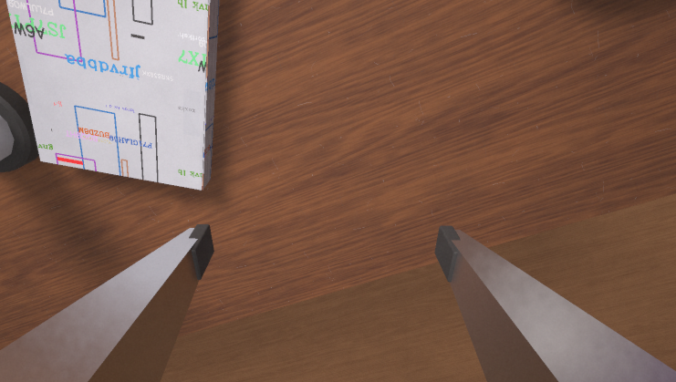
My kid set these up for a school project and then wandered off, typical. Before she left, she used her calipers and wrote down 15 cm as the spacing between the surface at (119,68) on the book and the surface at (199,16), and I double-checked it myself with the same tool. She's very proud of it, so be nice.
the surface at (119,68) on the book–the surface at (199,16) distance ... 15 cm
